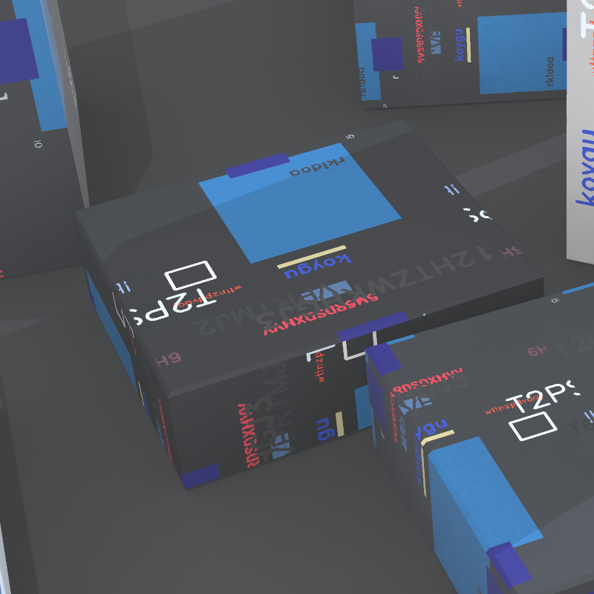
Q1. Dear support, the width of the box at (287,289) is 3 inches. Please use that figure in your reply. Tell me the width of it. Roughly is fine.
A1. 3 inches

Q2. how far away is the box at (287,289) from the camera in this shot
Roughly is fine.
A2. 12 inches

